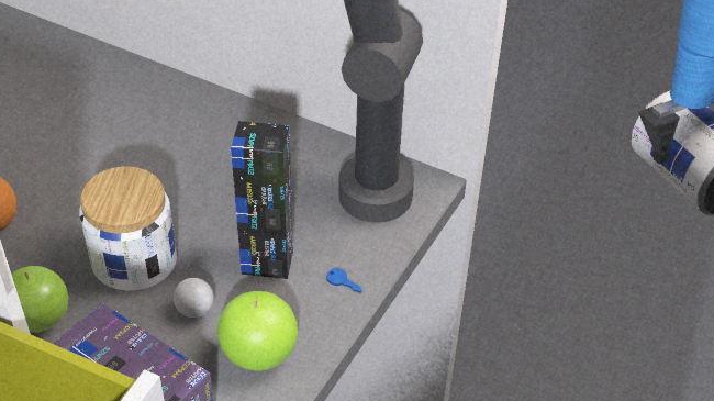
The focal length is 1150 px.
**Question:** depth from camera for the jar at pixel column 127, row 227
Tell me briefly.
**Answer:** The range from the camera to the jar at pixel column 127, row 227 is 1099 mm.

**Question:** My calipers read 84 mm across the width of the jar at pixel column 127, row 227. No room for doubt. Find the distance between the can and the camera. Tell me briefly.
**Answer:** The depth of the can is 1009 mm.

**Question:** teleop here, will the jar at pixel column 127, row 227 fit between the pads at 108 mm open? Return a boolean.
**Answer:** true

